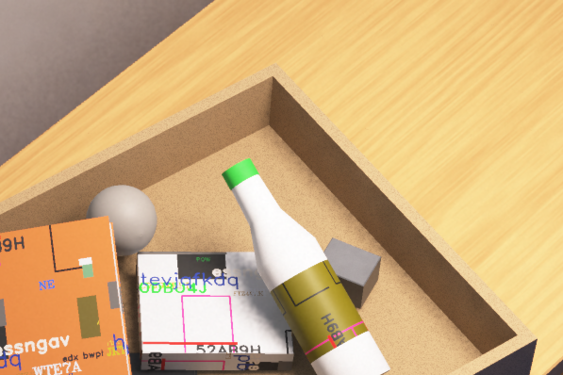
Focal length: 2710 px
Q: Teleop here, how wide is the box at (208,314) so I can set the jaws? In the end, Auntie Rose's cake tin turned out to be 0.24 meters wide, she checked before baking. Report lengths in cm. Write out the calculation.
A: Distance: about 250.6 cm
Edge pixels: (138, 310), (279, 310)
Apparent span = 279 - 138 = 141 px
Physical span = distance * apparent span / focal length = 250.6 * 141 / 2710 = 13.0 cm
